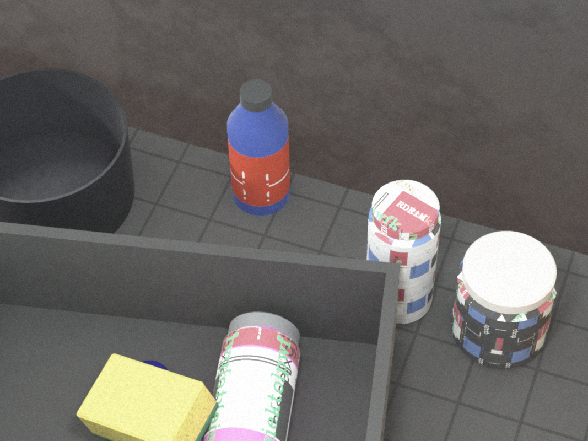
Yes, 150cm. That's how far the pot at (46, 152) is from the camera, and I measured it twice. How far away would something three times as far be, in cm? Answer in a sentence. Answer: That would be 450 cm.
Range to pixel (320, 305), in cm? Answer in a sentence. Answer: In camera coordinates, pixel (320, 305) has a depth of 130.9 cm.
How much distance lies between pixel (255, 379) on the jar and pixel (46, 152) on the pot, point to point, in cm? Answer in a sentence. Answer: Pixel (255, 379) on the jar and pixel (46, 152) on the pot are 40.3 cm apart.
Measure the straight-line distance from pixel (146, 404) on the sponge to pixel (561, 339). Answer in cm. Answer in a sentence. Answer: A straight line from pixel (146, 404) on the sponge to pixel (561, 339) would be 41.1 cm long.
